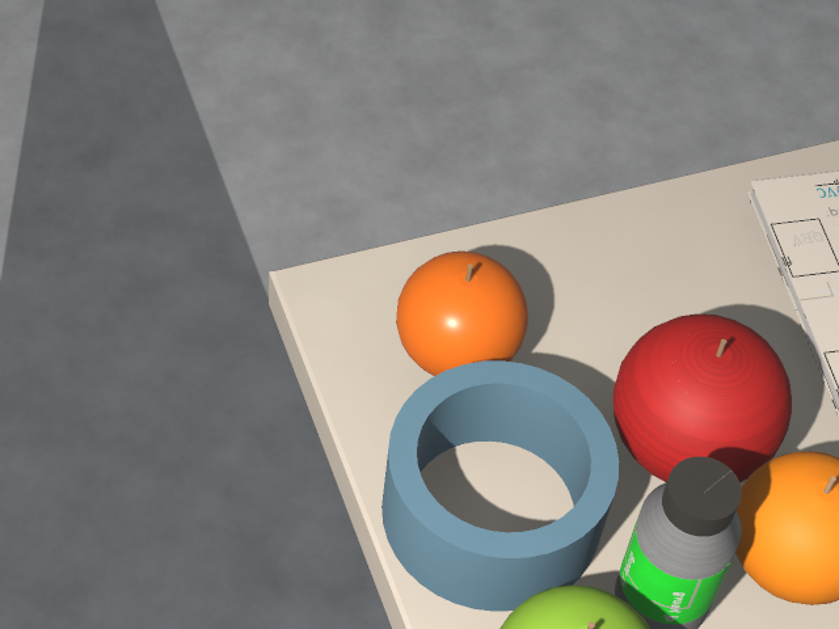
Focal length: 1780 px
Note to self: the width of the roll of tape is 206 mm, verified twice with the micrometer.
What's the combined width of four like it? 824 mm
